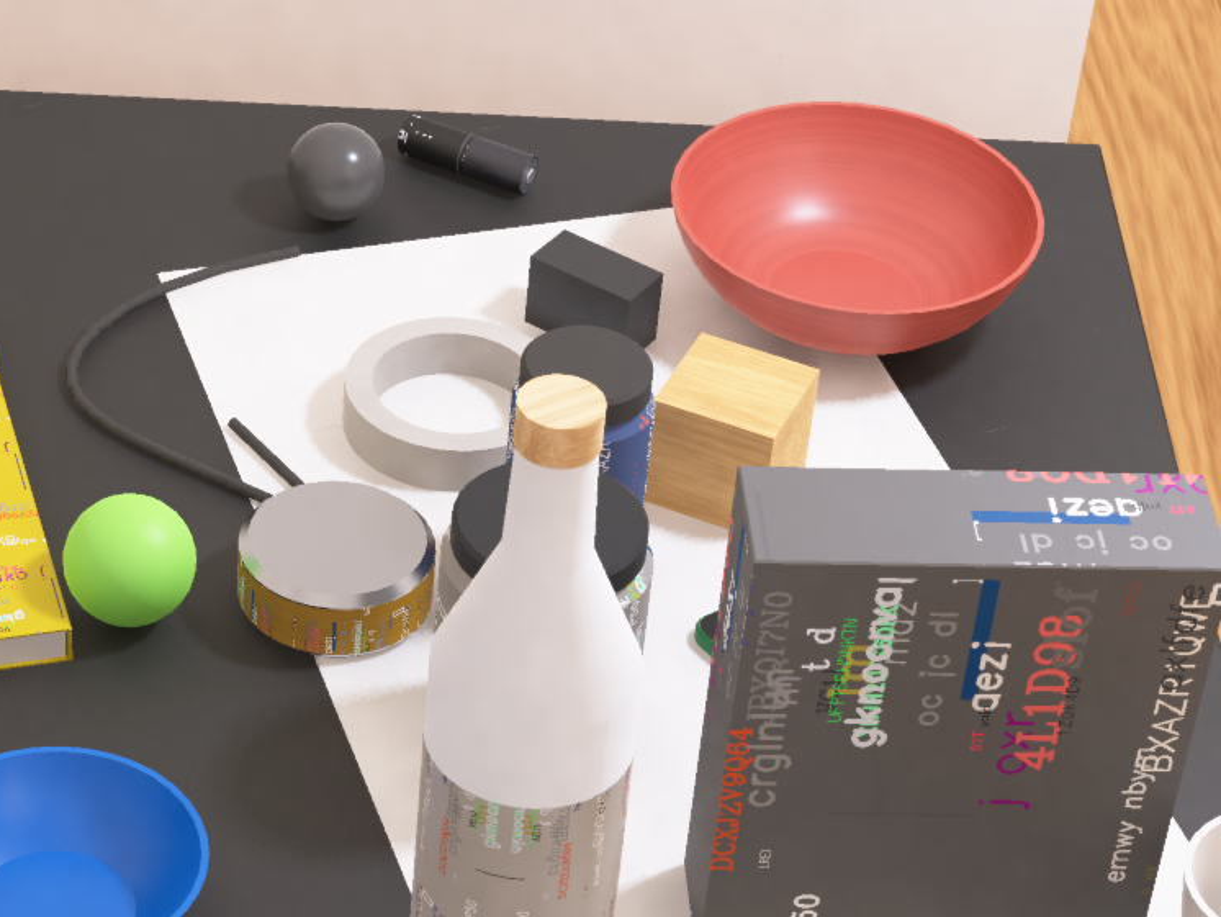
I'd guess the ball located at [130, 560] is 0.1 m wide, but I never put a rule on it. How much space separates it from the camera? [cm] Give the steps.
True span ≈ 5.5 cm
Edges: (64, 560), (195, 560)
Apparent span = 195 - 64 = 131 px
Focal length ≈ 3710 px
Distance = focal length * true span / apparent span = 3710 * 5.5 / 131 = 155.8 cm
